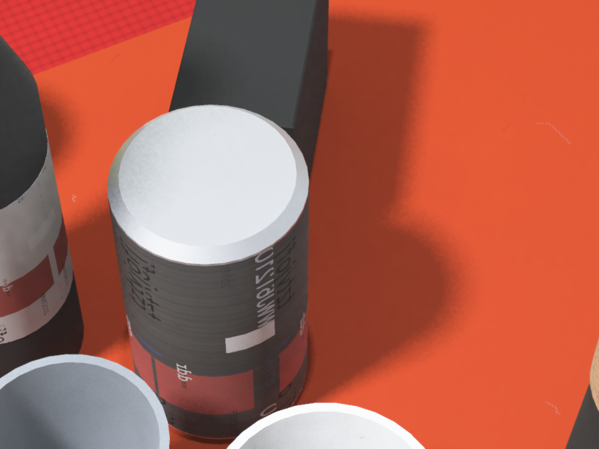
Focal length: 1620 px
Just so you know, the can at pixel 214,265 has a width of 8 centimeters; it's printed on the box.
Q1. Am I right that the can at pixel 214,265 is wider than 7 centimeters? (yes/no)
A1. Yes

